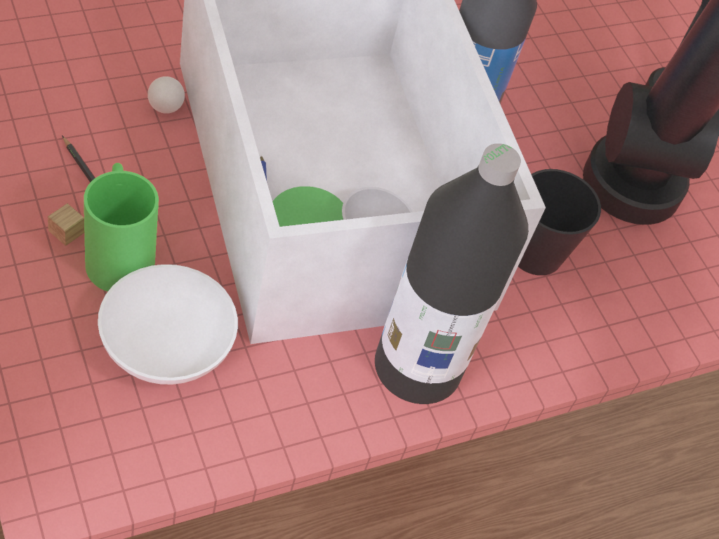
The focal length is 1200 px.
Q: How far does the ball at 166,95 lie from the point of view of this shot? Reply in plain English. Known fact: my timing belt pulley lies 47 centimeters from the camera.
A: Its depth is about 128.2 centimeters.
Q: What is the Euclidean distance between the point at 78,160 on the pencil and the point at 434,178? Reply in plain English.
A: Estimated: 38.2 centimeters.
